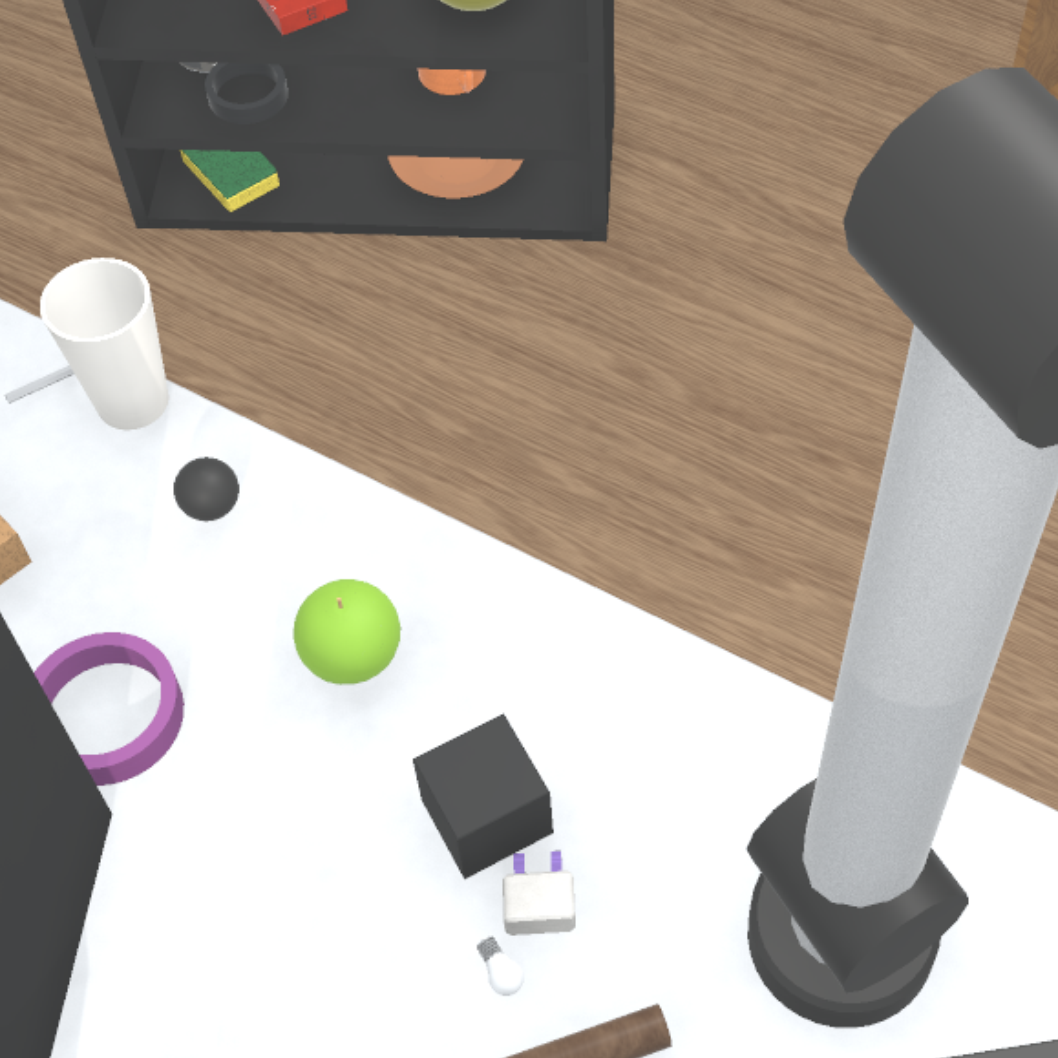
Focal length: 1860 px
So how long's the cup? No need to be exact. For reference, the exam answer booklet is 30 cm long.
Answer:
12 cm
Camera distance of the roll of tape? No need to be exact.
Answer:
118 cm
